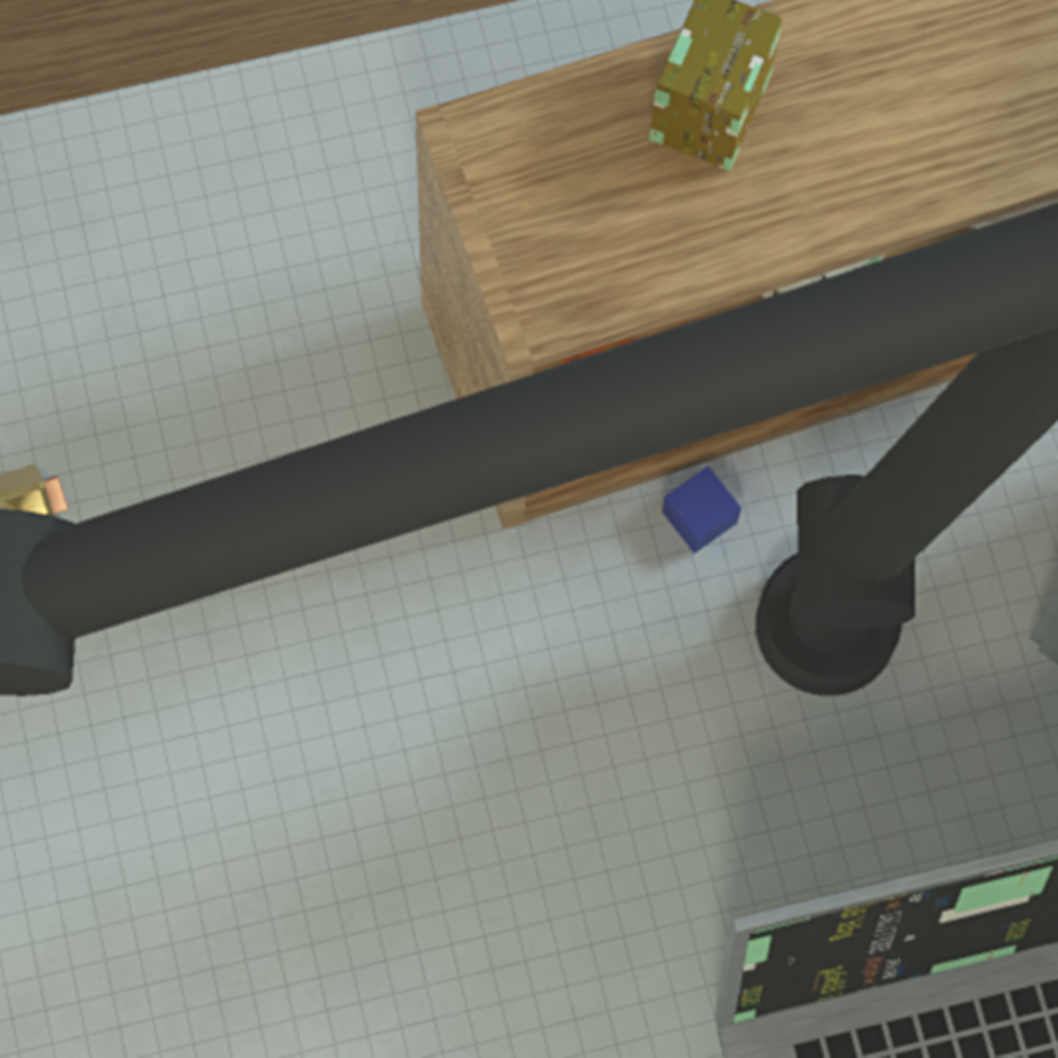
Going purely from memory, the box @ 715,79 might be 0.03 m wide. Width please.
0.05 m

